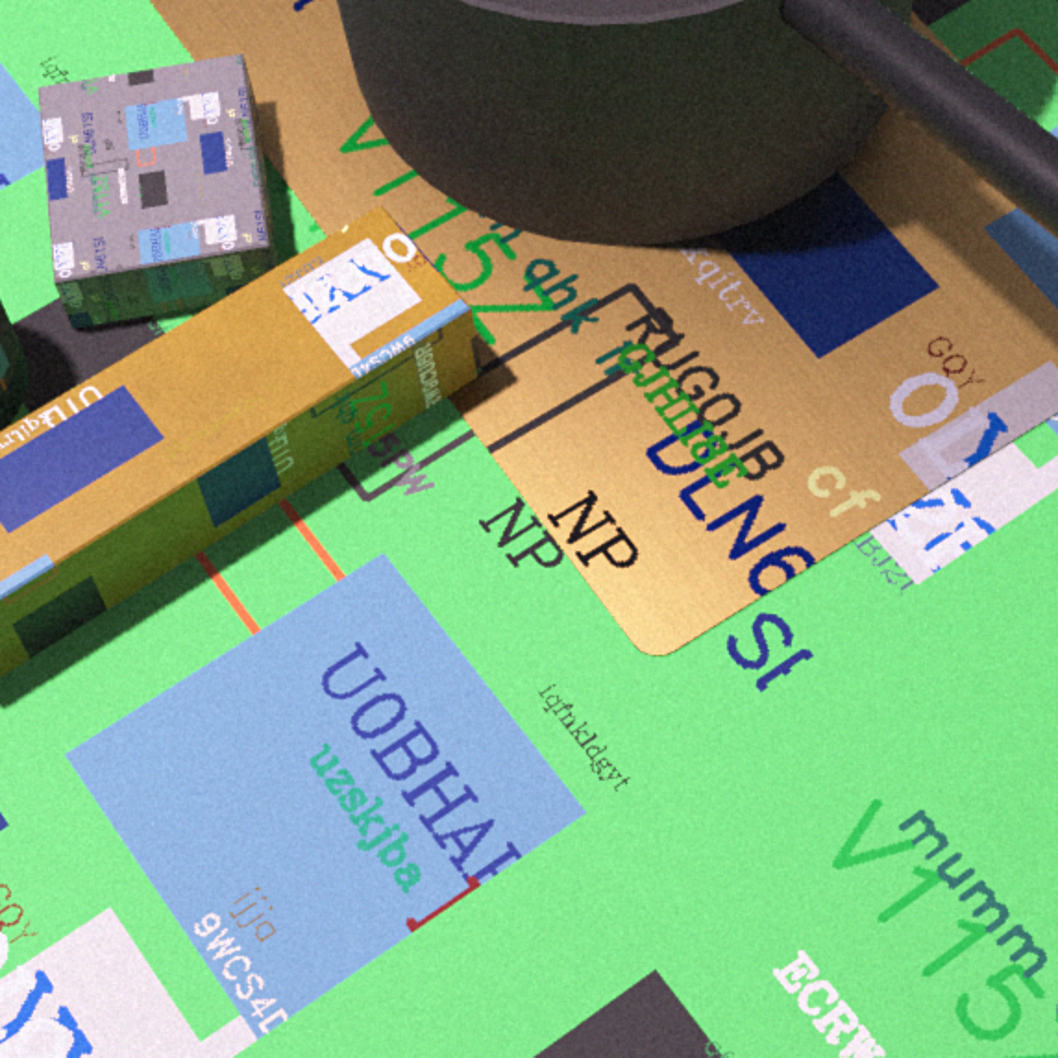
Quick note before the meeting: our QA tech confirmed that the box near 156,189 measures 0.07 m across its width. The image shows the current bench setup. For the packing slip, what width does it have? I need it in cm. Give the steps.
Physical size ~ 7.0 cm (as stated)
No estimate is needed, so the answer is 7.0 cm.
